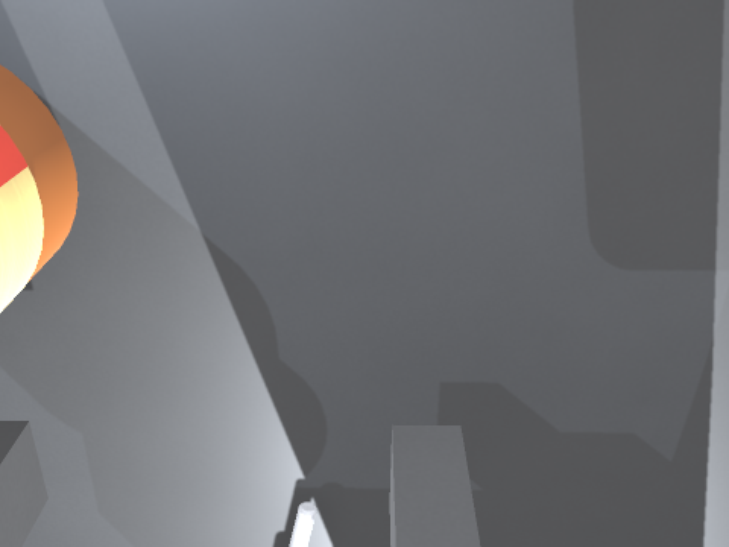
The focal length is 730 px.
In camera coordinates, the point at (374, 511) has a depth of 0.165 metres.
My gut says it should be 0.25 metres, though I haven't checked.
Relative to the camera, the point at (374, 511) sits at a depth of 0.165 metres.
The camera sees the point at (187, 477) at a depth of 0.162 metres.
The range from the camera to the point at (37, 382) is 0.151 metres.
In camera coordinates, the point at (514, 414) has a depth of 0.152 metres.
